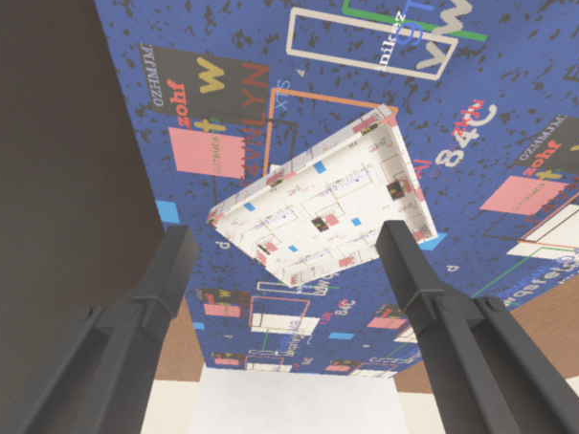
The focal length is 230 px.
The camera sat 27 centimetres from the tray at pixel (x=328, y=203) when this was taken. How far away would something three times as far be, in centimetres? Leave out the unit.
81
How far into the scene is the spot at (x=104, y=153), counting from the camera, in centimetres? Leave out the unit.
61.7
